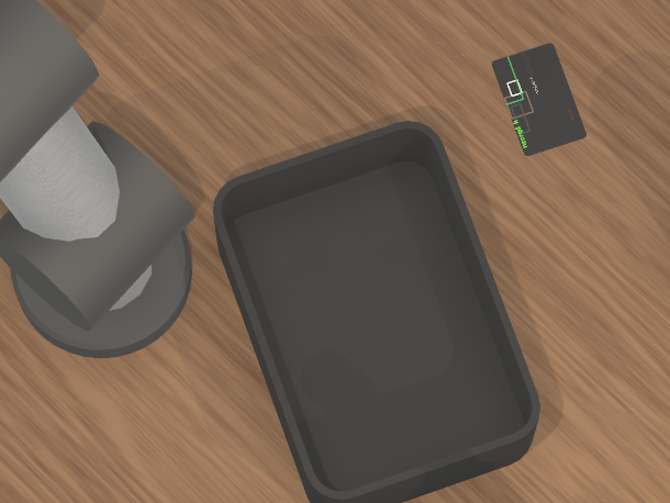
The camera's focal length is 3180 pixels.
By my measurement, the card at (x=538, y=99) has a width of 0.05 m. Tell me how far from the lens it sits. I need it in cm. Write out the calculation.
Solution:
Physical size ≈ 5.0 cm (your figure)
Opposite edges: (509, 110), (569, 88)
Apparent size = √((569 − 509)² + (110 − 88)²) = 64 px
Depth = focal length × physical size ÷ apparent size = 3180 × 5.0 ÷ 64 = 248.4 cm
